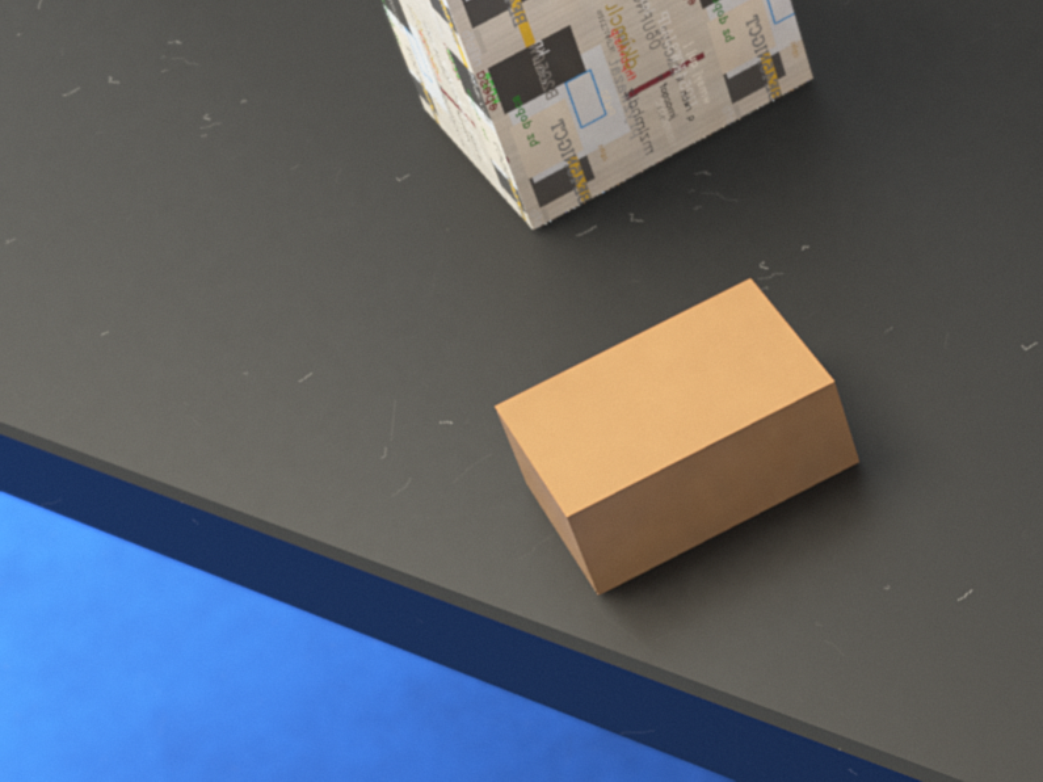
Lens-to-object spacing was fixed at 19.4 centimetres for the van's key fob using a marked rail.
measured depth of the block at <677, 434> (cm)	63.4
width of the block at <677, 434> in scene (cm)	6.5
